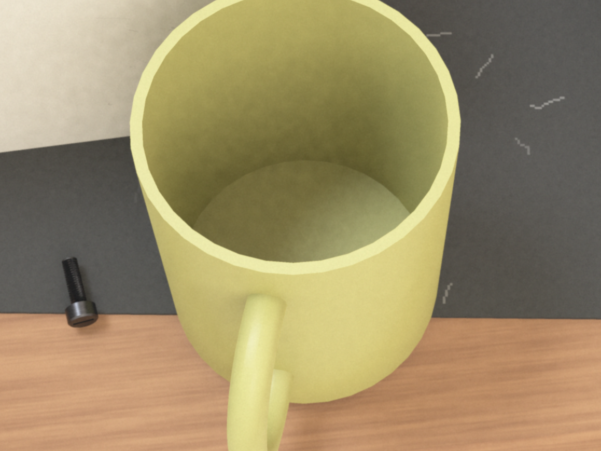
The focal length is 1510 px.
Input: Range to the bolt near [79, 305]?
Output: 45.5 cm
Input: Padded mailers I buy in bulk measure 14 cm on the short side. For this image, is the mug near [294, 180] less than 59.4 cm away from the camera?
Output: yes
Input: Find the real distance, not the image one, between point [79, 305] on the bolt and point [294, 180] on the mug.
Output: 7.8 cm
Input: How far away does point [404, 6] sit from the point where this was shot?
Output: 50.6 cm
